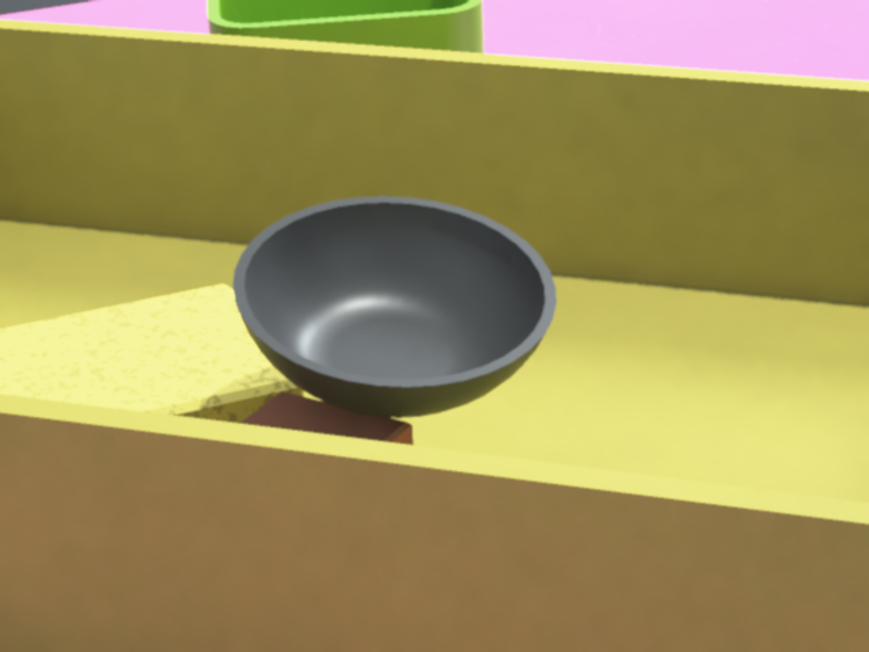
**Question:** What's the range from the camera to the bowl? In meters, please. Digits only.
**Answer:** 0.633

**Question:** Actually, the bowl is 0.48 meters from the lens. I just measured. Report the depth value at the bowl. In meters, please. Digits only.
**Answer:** 0.48

